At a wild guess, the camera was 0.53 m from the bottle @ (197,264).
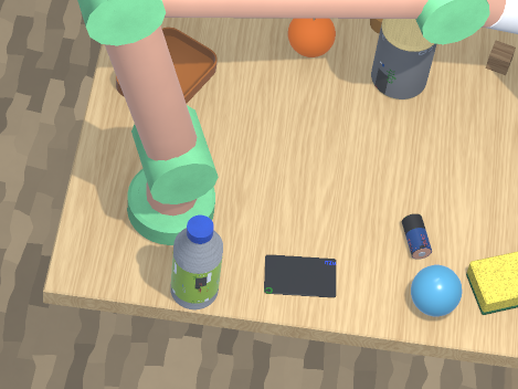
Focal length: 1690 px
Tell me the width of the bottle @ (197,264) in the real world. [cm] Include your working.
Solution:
Depth ≈ 190.9 cm
Opposite edges: (172, 260), (221, 264)
Span in the image = √((221 - 172)² + (264 - 260)²) = 49 px
Physical span = depth · span in the image / focal length = 190.9 · 49 / 1690 = 5.5 cm
